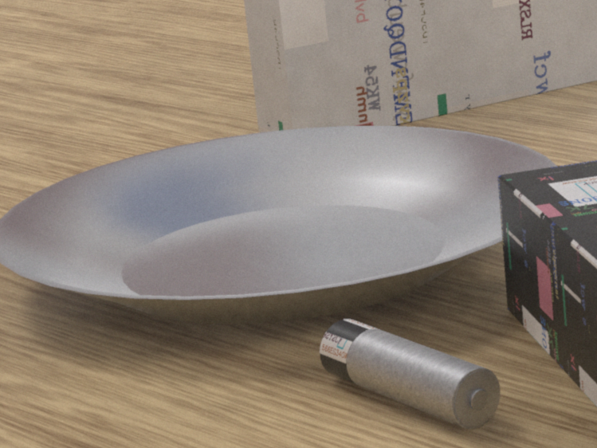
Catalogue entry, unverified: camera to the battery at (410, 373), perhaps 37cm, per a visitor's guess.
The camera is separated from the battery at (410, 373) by 59cm.
